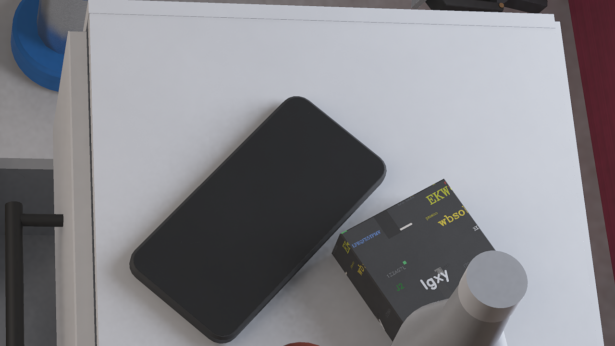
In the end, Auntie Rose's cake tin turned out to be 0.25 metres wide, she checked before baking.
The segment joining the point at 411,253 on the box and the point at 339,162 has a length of 0.08 metres.
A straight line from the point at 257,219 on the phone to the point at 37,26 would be 0.87 metres long.
